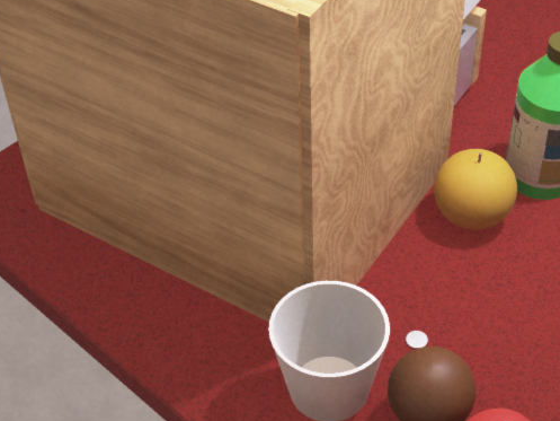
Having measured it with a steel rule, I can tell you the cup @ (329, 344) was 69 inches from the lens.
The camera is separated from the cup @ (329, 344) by 69 inches.
